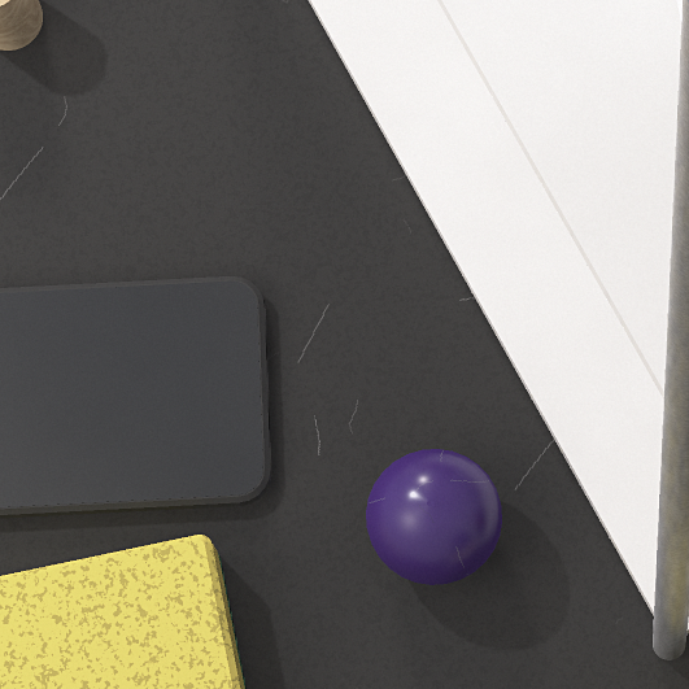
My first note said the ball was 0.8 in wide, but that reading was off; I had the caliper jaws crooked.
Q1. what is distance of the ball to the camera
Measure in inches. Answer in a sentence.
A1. Its depth is about 41.1 in.

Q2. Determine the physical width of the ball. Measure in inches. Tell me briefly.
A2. Around 1.5 in across.

